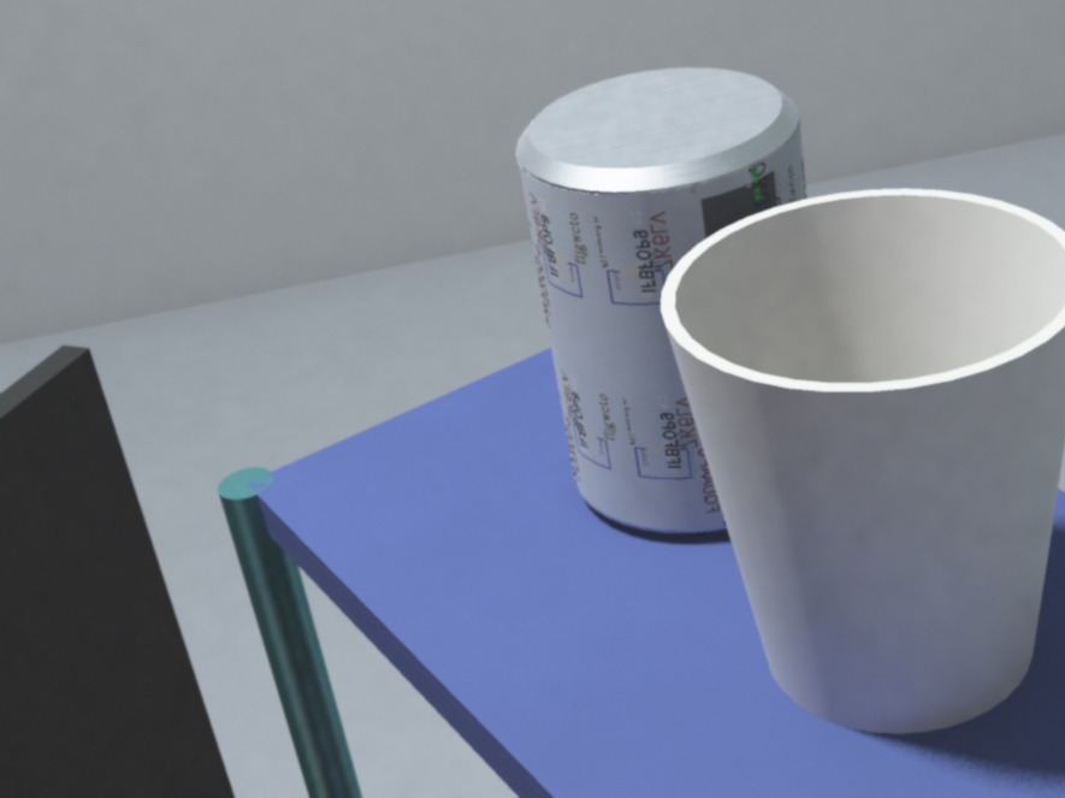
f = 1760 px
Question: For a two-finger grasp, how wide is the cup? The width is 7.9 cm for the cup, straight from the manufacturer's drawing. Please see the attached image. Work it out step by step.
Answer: Physical size ≈ 7.9 cm (as stated)
Answer: 7.9 cm
